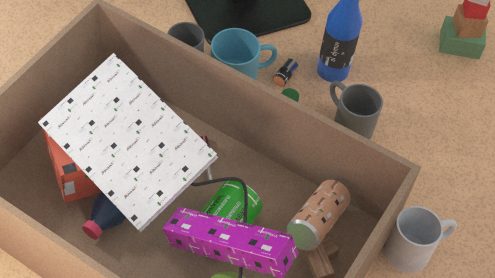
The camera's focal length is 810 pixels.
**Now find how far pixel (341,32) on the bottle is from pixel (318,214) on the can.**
approximately 0.35 meters

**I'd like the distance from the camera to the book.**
approximately 1.23 meters

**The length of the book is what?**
approximately 0.24 meters

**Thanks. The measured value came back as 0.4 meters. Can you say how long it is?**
0.4 meters

